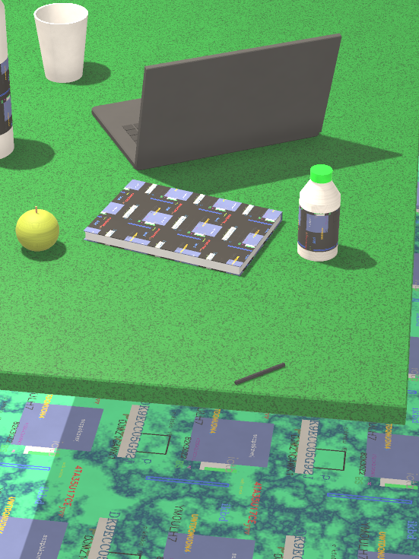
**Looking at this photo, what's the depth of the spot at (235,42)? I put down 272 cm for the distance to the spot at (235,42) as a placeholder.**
Depth: 279 cm.

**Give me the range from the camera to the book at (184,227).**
I'd estimate 222 cm.

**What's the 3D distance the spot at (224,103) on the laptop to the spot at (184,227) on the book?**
Somewhere around 24 cm.

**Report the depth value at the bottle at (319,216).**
214 cm, roughly.

